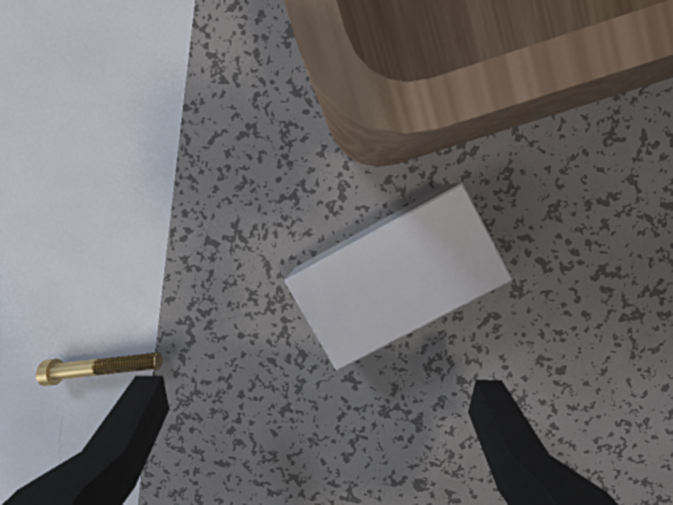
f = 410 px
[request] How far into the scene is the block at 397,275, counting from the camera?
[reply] 119 mm
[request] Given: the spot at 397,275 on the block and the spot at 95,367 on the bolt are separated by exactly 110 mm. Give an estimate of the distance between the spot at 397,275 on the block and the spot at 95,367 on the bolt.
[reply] 110 mm
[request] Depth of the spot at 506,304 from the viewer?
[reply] 142 mm
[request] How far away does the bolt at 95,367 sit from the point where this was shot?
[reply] 144 mm
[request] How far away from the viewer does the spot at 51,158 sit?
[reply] 144 mm
